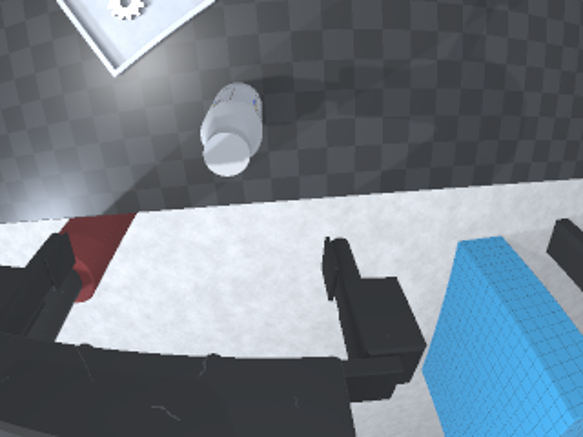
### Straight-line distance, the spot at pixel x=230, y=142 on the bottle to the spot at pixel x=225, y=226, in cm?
103.4cm

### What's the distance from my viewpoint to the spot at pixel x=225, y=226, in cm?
124.4cm

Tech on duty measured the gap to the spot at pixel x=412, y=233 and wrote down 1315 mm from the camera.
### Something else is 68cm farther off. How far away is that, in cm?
199.5cm

